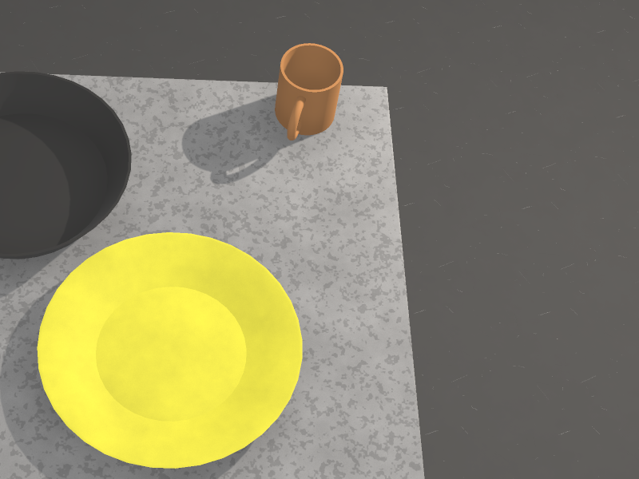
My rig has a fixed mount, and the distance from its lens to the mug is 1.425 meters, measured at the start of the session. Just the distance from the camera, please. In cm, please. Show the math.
Depth ≈ 142.5 cm, as given
There's nothing to calculate: the depth is 142.5 cm.
